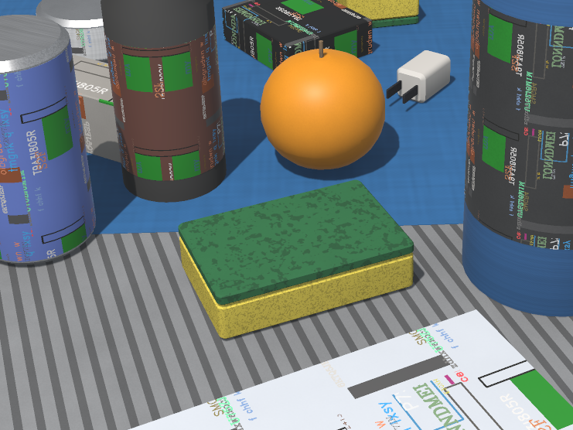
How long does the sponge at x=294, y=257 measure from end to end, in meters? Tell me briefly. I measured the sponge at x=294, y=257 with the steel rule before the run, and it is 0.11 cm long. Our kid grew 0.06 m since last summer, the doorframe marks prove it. It looks closer to 0.11 m, so I'd double-check that 0.11 cm.
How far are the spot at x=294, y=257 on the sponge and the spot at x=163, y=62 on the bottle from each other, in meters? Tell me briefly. About 0.13 m apart.
